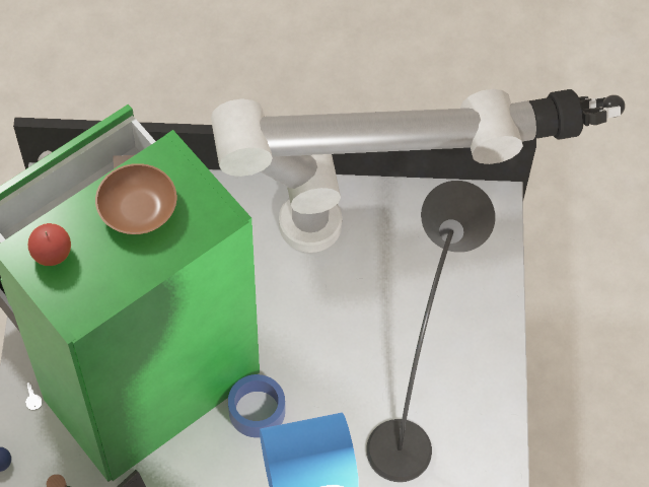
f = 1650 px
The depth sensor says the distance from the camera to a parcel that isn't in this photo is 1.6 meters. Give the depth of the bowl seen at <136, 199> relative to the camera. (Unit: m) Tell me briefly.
Around 2.45 meters.
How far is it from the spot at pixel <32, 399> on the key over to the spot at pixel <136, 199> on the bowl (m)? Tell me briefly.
About 0.61 meters, straight-line.
